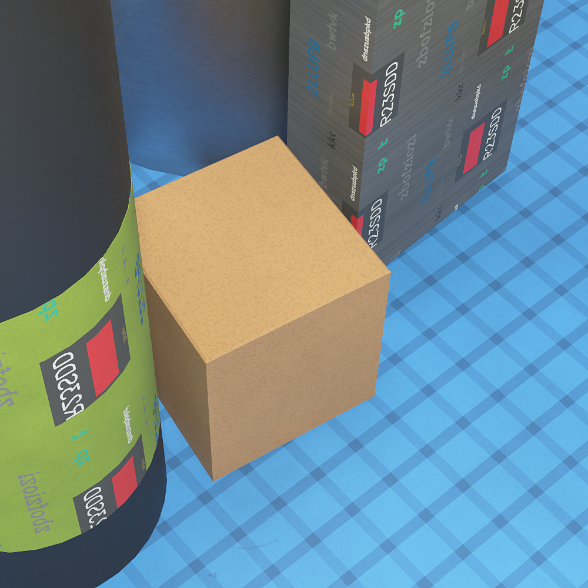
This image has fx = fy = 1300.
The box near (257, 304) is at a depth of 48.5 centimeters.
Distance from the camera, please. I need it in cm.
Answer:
48.5 centimeters
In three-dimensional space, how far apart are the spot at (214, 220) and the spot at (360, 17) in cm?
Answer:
9.7 centimeters
